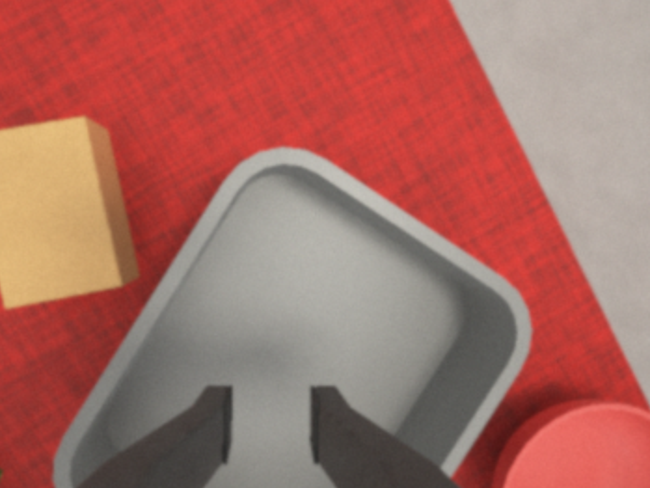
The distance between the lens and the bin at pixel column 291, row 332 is 24 cm.
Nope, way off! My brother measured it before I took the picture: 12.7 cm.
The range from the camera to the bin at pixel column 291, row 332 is 12.7 cm.
